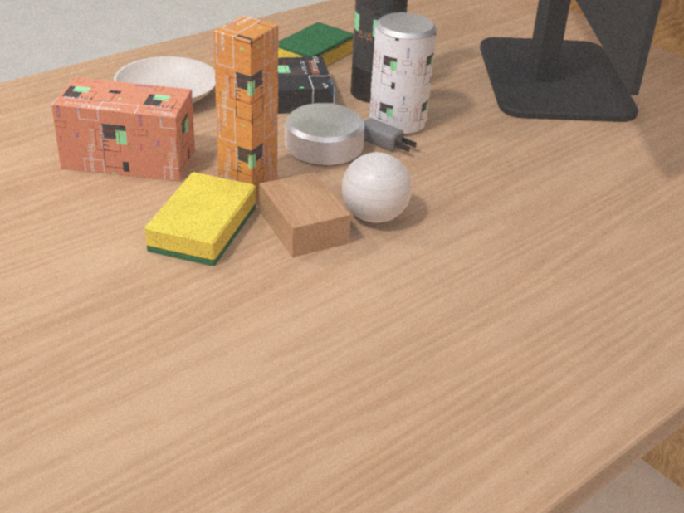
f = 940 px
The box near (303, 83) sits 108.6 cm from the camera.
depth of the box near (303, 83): 108.6 cm
